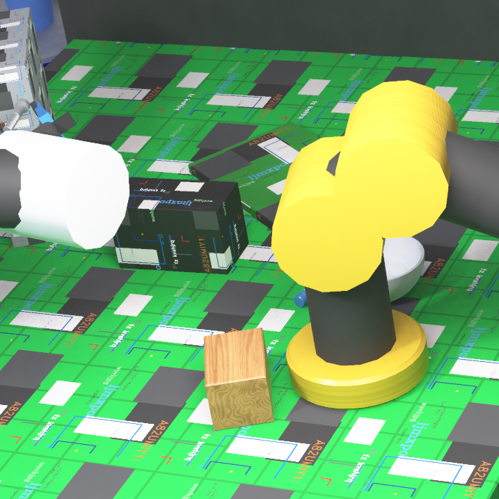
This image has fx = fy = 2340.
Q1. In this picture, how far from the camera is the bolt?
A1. 2.54 m

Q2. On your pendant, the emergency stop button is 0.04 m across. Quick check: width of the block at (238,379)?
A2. 0.06 m

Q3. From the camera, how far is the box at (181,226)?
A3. 2.56 m

